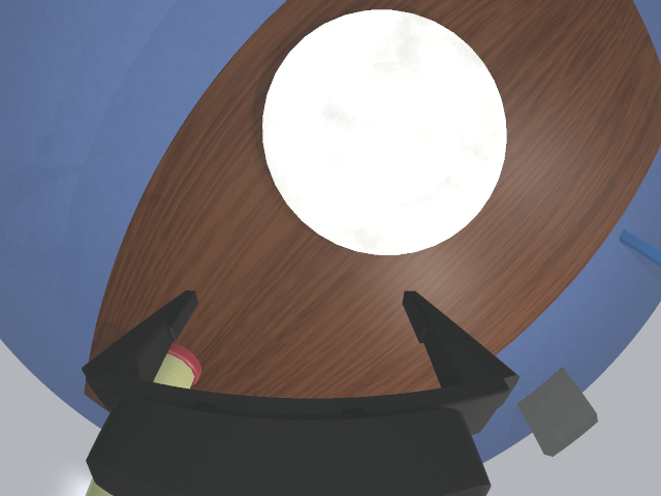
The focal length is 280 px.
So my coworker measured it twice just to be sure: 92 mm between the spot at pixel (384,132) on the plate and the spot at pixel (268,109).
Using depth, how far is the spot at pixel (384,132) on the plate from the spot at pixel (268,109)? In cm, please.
9.2 centimetres

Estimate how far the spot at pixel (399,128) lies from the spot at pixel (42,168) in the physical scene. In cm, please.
159.5 centimetres

